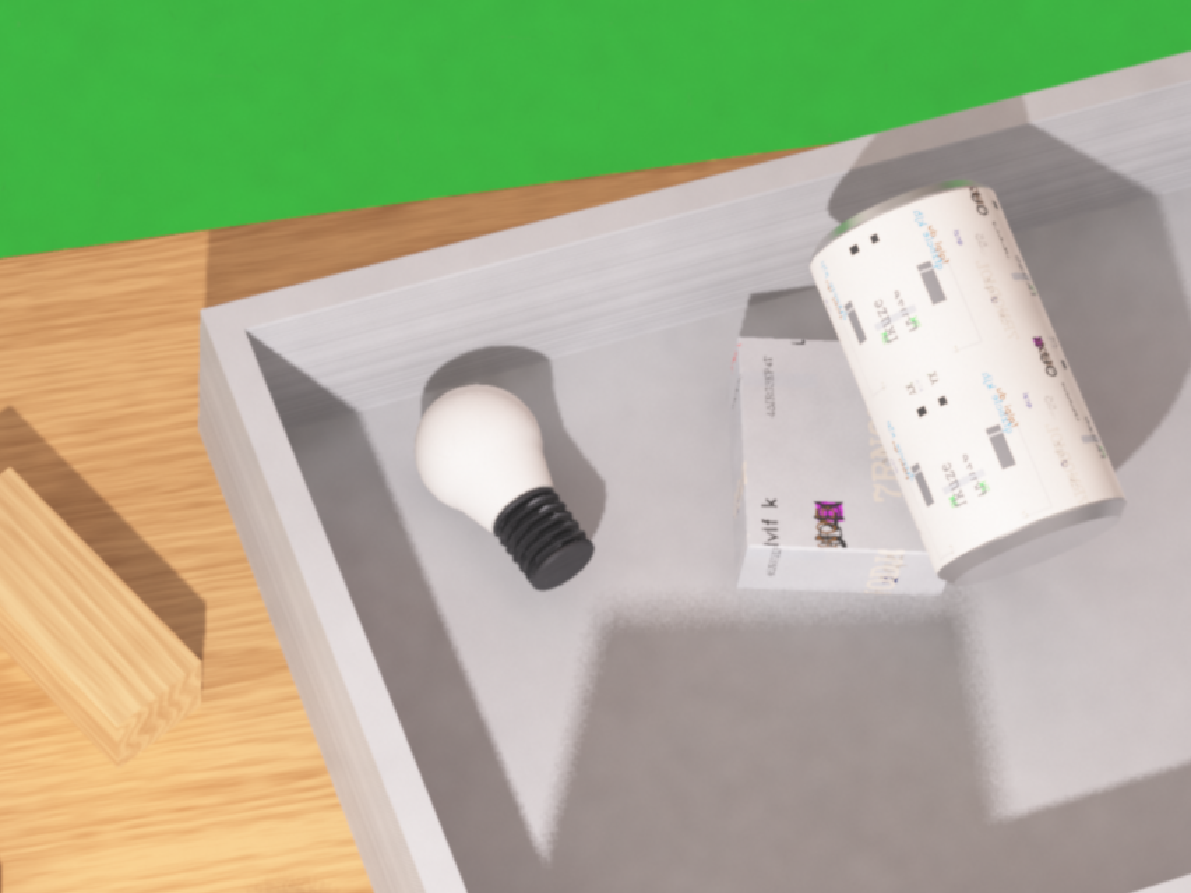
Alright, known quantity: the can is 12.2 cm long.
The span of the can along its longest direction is 12.2 cm.
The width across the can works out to 6.1 cm.
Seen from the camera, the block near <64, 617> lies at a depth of 110 cm.
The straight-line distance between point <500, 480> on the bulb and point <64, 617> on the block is 14.4 cm.
